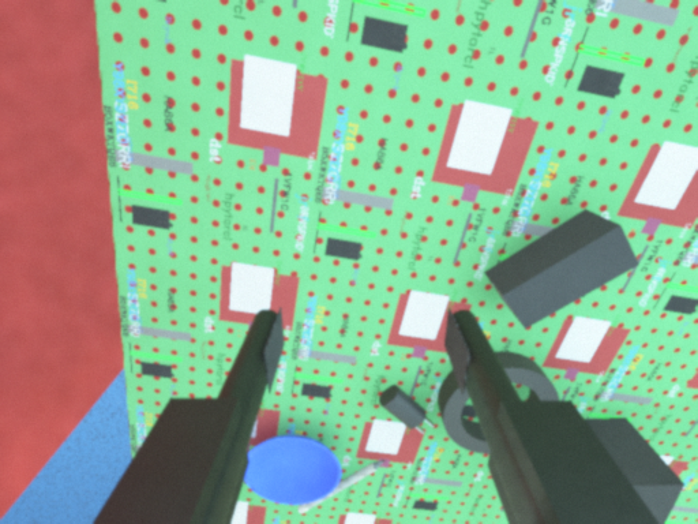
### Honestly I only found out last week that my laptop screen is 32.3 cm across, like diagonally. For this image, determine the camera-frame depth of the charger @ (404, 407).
35 cm

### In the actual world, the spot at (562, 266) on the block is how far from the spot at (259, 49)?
26 cm

